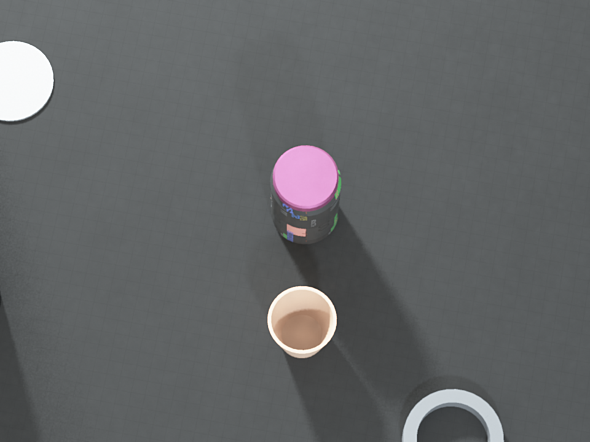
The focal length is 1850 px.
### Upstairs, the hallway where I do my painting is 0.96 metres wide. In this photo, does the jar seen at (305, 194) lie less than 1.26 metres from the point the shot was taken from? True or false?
False.

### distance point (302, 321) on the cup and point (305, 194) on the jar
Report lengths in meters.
Point (302, 321) on the cup and point (305, 194) on the jar are 0.17 metres apart.

